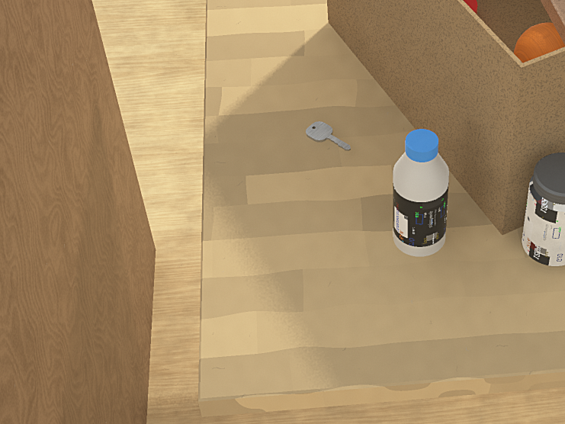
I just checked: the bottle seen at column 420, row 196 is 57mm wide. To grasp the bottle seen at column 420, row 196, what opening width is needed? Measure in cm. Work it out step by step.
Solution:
Actual span = 5.7 cm, as given
Answer: 5.7 cm
